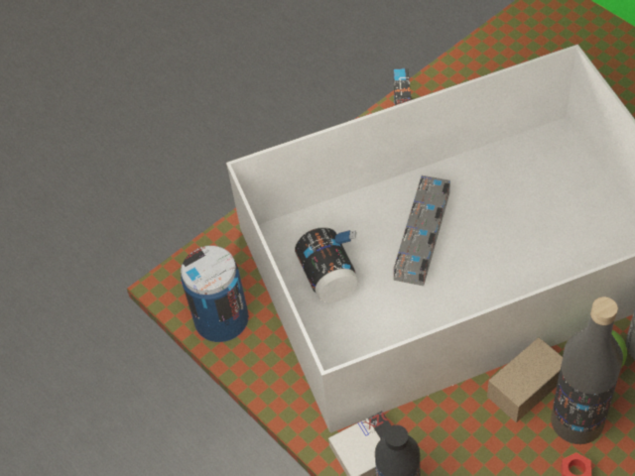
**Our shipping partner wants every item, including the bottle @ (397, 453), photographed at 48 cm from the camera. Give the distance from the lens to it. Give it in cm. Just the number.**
145

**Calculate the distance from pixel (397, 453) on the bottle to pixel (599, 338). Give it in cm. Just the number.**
29

